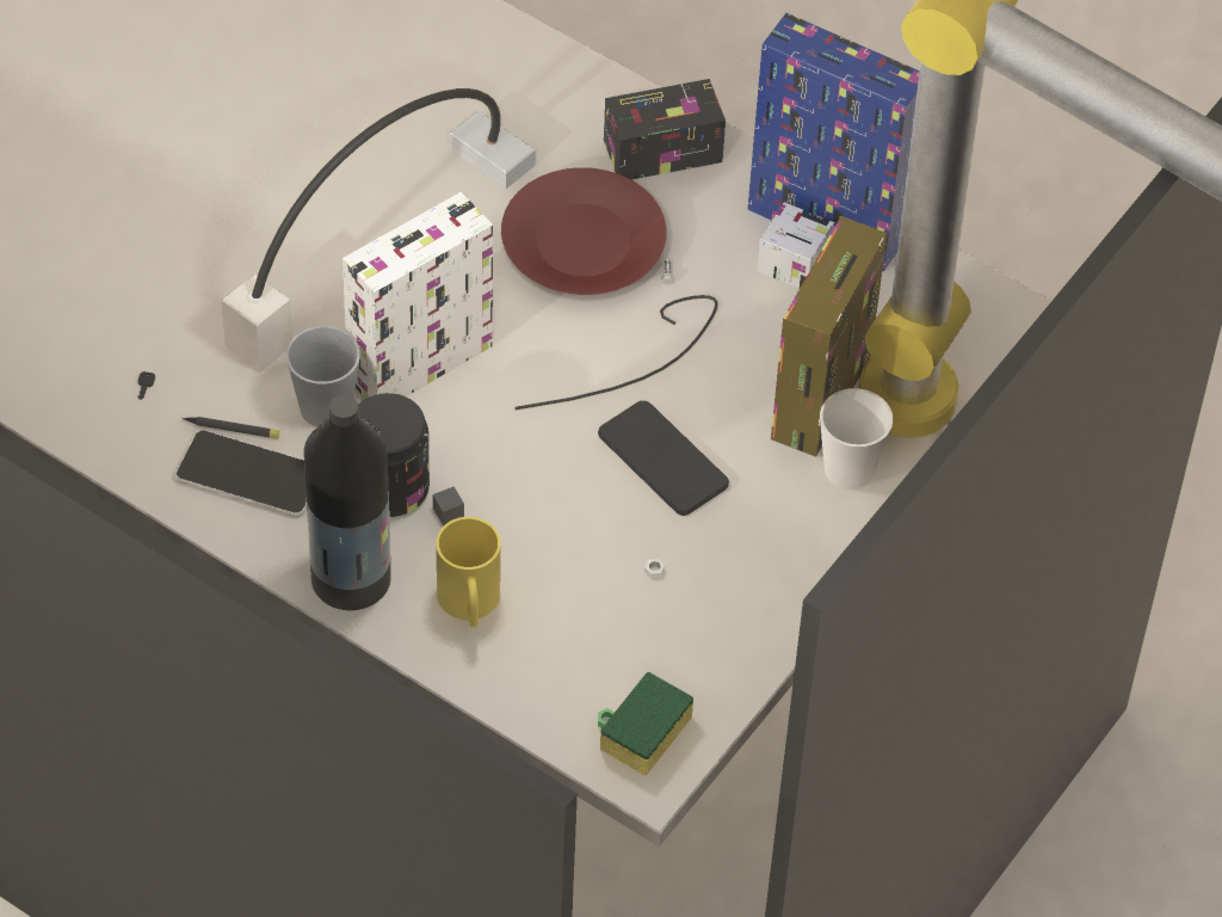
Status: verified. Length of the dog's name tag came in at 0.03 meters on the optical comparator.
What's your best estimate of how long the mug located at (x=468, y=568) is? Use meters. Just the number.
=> 0.11
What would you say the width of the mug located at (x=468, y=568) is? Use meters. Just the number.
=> 0.07
